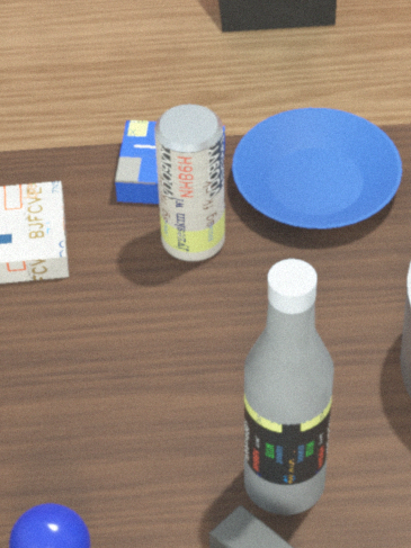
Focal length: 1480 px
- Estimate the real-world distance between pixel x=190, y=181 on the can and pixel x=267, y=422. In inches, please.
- around 9.7 in
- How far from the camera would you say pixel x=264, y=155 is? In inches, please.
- around 51.2 in
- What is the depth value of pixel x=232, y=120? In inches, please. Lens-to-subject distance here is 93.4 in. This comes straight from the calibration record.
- 93.4 in
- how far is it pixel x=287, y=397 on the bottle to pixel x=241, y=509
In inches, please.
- around 4.1 in
